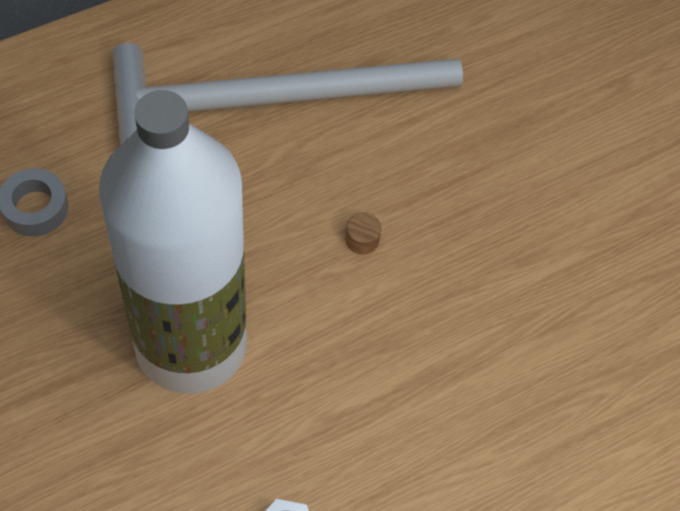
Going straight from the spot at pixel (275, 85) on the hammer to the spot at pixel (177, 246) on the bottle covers 14 inches.
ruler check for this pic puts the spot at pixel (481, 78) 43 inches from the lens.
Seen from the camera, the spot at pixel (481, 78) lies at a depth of 43 inches.
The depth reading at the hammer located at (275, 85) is 41 inches.
